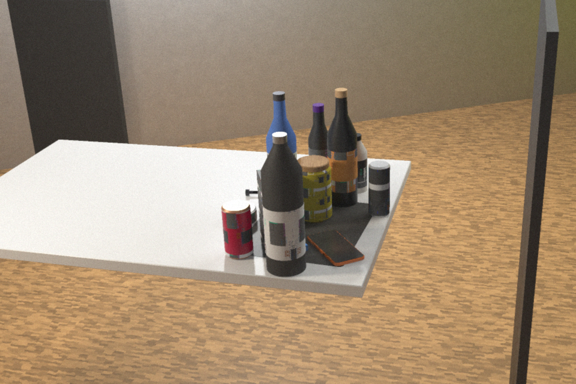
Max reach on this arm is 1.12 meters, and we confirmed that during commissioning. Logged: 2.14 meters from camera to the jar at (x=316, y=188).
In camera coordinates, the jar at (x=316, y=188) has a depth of 2.14 meters.
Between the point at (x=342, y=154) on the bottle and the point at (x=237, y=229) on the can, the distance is 0.42 meters.
